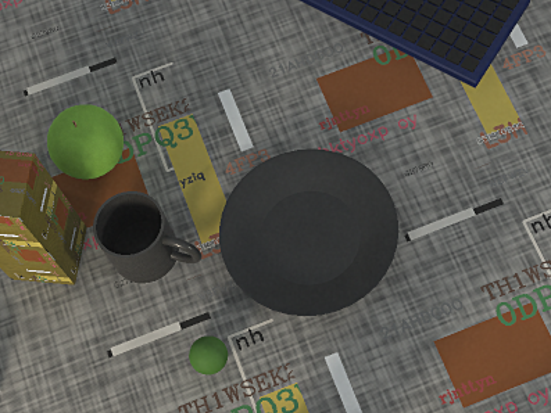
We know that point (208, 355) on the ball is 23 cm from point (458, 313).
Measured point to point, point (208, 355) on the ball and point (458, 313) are 23 cm apart.
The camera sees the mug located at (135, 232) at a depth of 106.2 cm.
